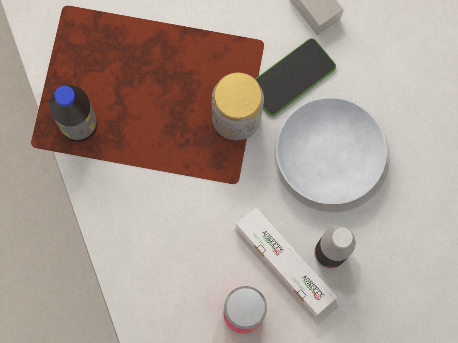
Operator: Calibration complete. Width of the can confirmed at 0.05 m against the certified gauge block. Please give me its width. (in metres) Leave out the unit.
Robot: 0.05
